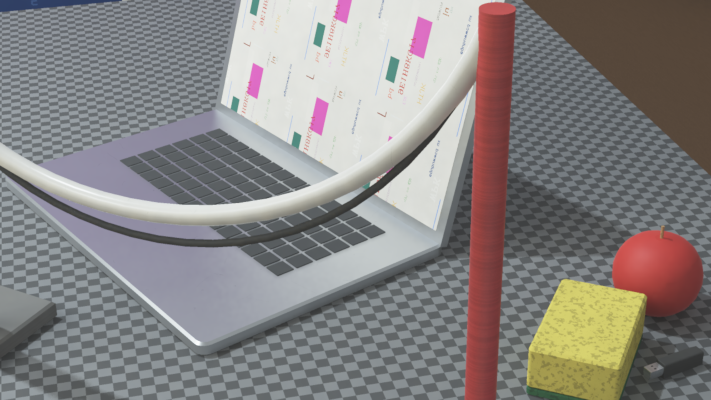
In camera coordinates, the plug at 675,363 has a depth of 0.903m.
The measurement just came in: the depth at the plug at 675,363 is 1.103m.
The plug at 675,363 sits 1.103m from the camera.
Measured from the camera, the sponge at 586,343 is 1.072m away.
